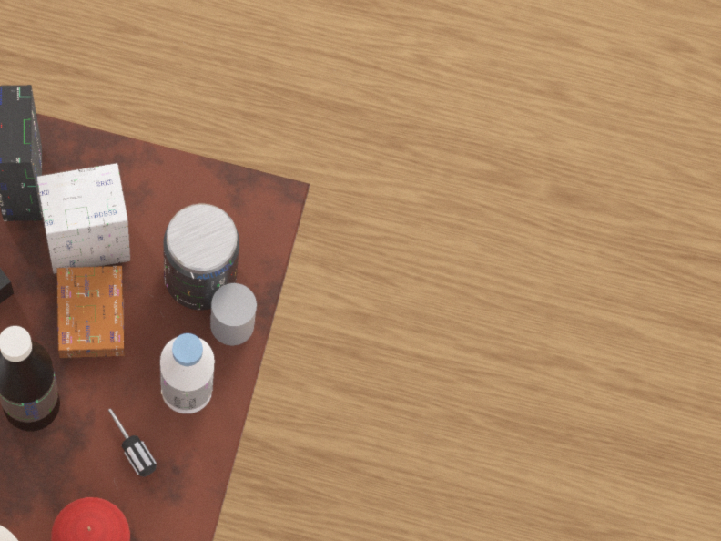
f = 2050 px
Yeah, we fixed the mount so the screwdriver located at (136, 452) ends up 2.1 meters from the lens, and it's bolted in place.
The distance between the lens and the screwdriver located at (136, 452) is 2.1 meters.
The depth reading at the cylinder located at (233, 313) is 2.1 meters.
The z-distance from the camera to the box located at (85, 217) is 2.1 meters.
